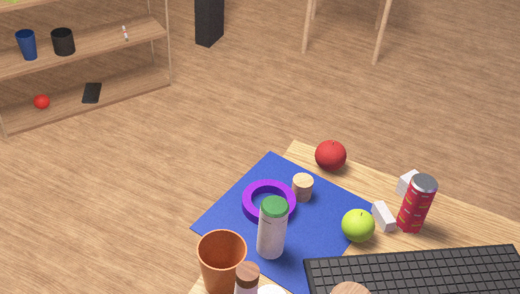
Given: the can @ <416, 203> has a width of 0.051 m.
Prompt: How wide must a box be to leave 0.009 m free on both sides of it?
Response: 0.069 m

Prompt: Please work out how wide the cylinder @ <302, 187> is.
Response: 0.041 m

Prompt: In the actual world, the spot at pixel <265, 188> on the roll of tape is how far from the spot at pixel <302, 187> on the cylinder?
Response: 0.085 m

